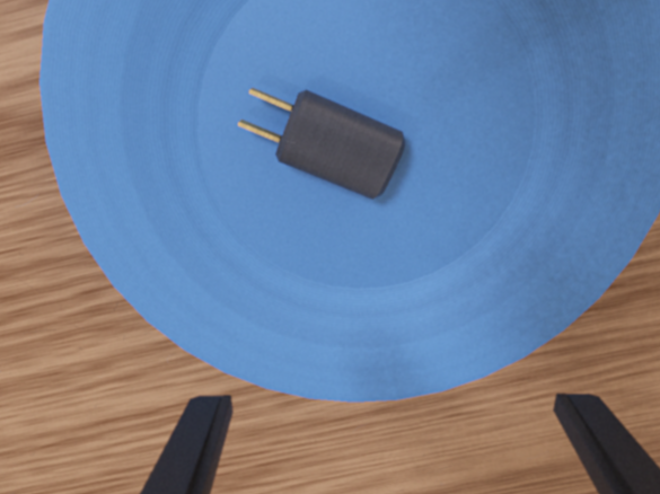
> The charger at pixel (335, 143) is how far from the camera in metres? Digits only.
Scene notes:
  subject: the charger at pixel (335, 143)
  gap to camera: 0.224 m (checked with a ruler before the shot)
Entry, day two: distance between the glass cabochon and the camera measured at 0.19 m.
0.224
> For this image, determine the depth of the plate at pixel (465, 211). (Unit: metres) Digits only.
0.261
